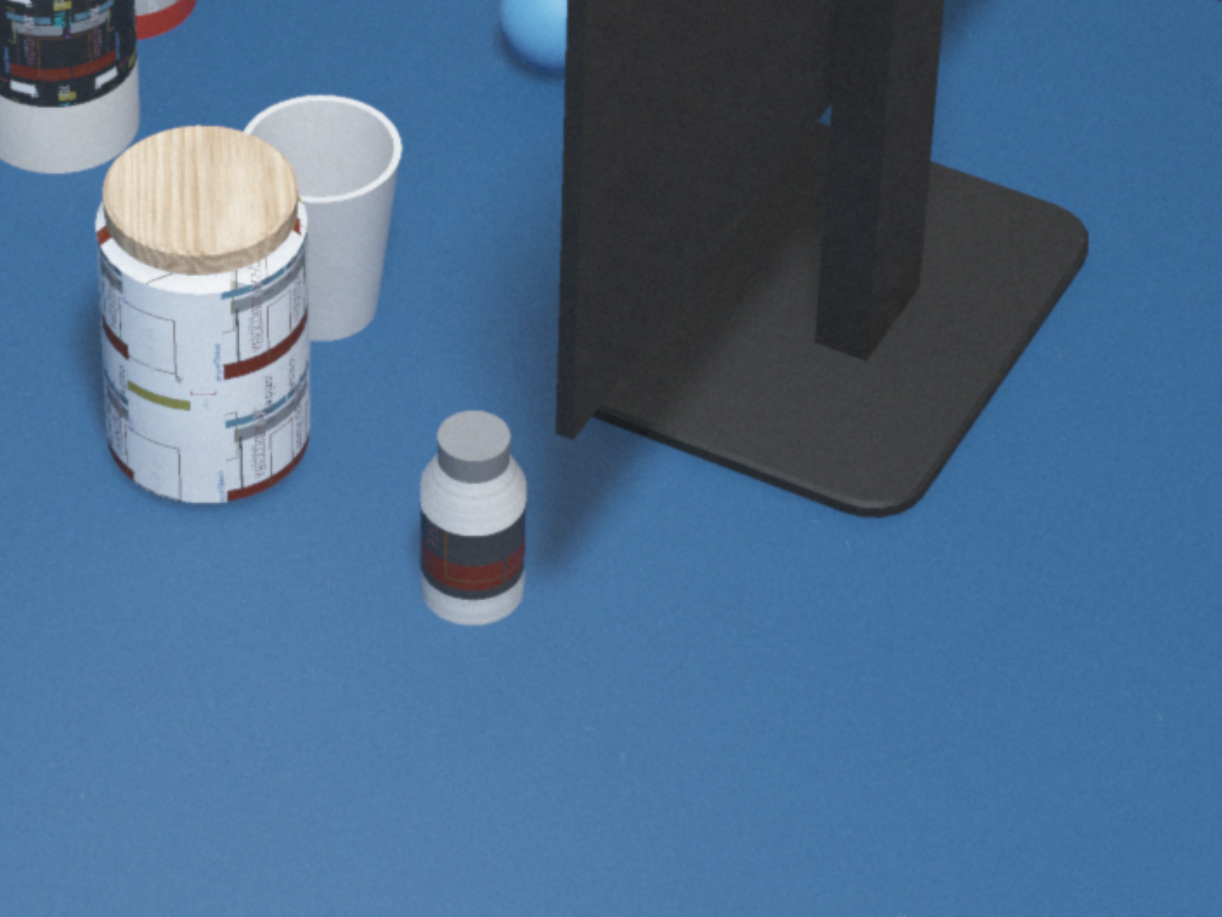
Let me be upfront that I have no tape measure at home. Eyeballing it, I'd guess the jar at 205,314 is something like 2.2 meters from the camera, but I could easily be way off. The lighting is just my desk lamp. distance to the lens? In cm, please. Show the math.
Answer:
Real size ≈ 16.4 cm
Edges: (197, 126), (211, 501)
Apparent size = √((211 − 197)² + (501 − 126)²) = 375 px
Focal length ≈ 5380 px
Distance = focal length × real size ÷ apparent size = 5380 × 16.4 ÷ 375 = 235.3 cm
